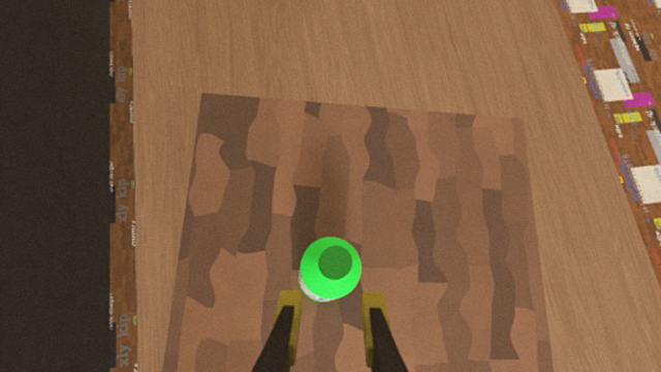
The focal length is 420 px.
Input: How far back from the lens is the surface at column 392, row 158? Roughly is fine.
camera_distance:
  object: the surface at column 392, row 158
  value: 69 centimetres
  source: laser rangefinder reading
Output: It's 69 centimetres, as stated.
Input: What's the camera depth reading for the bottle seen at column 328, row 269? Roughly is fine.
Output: That's 47 centimetres.
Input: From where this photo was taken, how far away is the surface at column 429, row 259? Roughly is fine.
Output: The camera is 64 centimetres from the surface at column 429, row 259.
